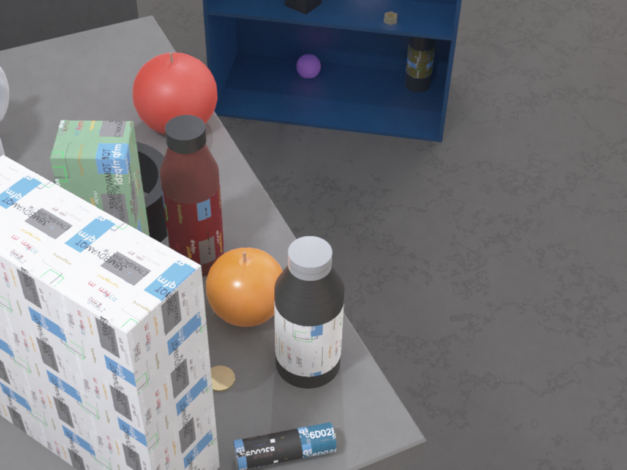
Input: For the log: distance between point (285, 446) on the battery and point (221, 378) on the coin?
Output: The distance is about 8.7 centimetres.
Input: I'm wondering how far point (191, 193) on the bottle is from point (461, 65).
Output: Estimated: 176.5 centimetres.
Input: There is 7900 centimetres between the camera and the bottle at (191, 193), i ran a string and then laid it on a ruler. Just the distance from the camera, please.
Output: Roughly 75.6 centimetres. The 7900 centimetres figure must have the wrong number or unit.
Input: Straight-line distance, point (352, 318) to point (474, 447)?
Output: Close to 33.9 centimetres.
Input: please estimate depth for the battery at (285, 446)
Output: Its depth is about 68.7 centimetres.
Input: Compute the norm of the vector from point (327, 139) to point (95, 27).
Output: Somewhere around 105.7 centimetres.
